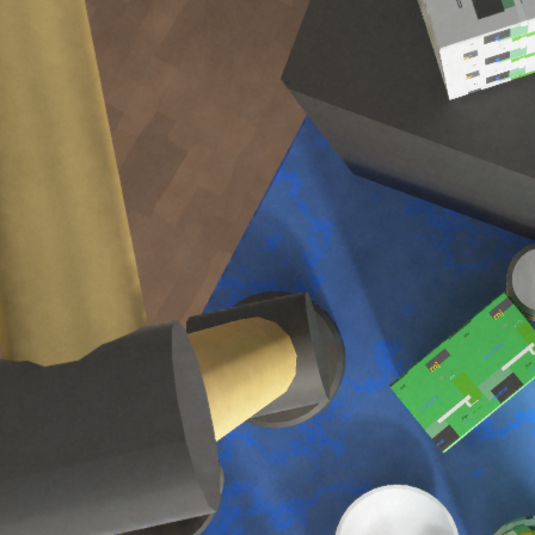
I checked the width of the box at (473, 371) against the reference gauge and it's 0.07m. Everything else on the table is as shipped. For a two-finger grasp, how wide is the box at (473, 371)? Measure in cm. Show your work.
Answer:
Real span = 7.0 cm (given)
So the width is 7.0 cm.
